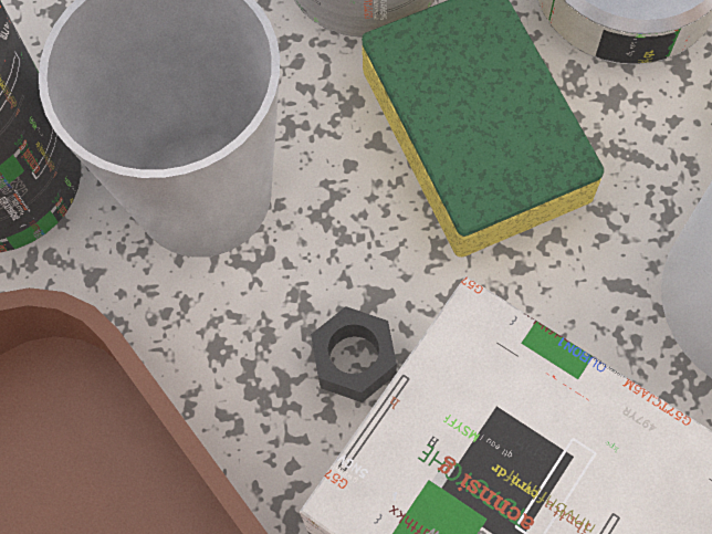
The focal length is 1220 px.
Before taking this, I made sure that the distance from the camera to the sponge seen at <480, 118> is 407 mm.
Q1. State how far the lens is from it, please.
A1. 407 mm

